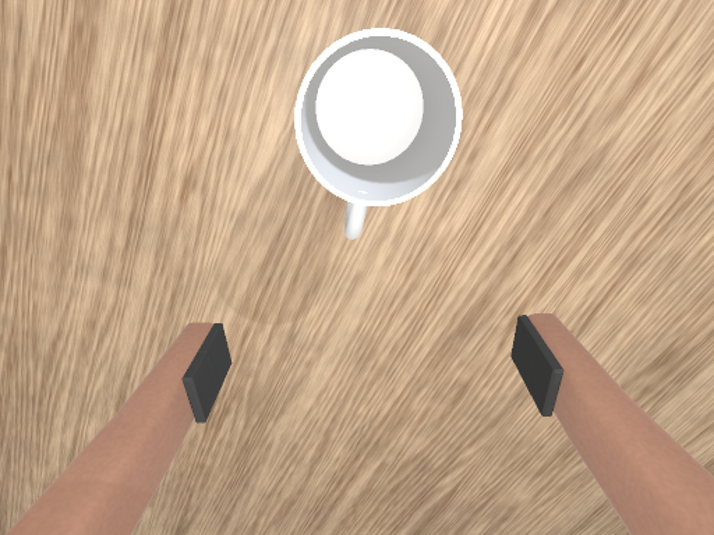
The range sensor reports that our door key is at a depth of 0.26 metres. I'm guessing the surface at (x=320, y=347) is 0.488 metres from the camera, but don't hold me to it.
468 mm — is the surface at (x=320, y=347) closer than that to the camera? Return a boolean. True
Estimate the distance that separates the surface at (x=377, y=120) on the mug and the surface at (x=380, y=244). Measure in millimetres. 103 mm.
